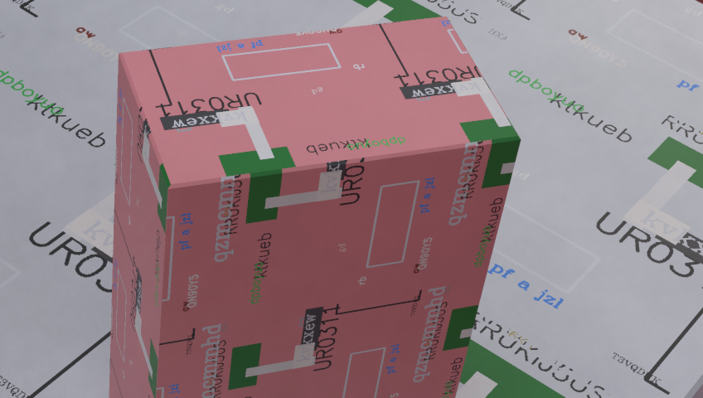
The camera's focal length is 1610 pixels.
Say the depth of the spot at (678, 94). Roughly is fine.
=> The camera is 75 cm from the spot at (678, 94).
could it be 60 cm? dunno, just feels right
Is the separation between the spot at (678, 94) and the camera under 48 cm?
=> No.
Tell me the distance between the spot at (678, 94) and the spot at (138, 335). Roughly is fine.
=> Straight line: 35 cm.
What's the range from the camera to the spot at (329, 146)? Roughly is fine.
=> Roughly 43 cm.
